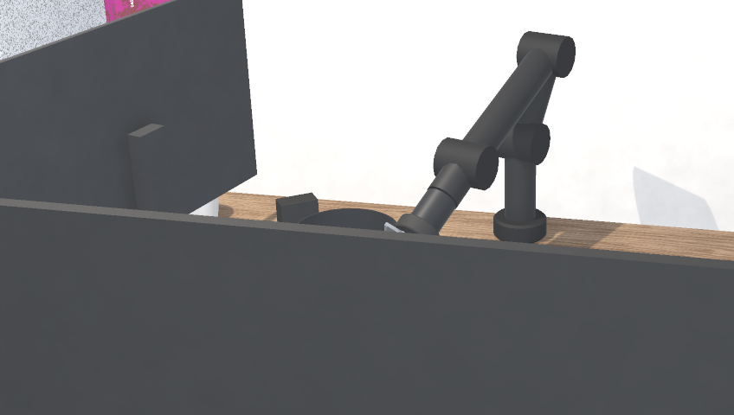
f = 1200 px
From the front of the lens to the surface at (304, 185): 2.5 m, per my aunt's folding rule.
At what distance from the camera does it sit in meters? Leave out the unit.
2.5
